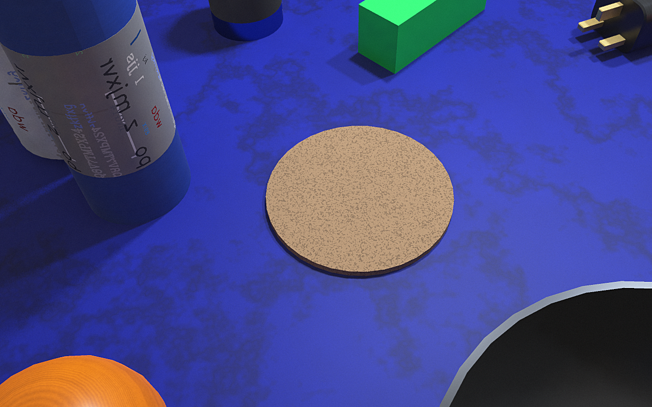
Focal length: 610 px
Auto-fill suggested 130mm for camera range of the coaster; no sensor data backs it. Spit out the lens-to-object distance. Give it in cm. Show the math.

Actual size: about 10.3 cm
Endpoints: (266, 200), (453, 200)
Apparent size = 453 - 266 = 187 px
Distance from the camera = focal length * actual size / apparent size = 610 * 10.3 / 187 = 33.6 cm
